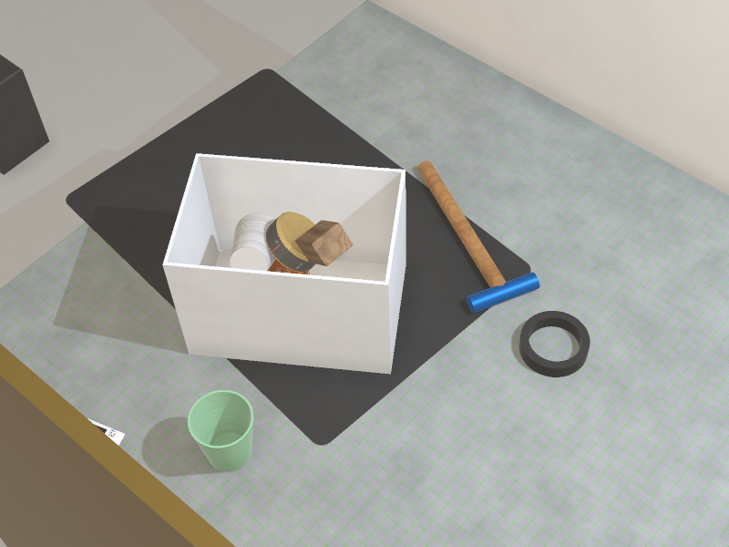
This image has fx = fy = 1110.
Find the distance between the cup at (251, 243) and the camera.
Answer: Looks like 5.1 ft.
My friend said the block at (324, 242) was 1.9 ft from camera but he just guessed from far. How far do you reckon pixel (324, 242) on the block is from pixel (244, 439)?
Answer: Roughly 0.9 ft.
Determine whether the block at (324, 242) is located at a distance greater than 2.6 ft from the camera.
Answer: Yes.
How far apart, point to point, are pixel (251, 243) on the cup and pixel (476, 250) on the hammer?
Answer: It comes to 1.2 ft.
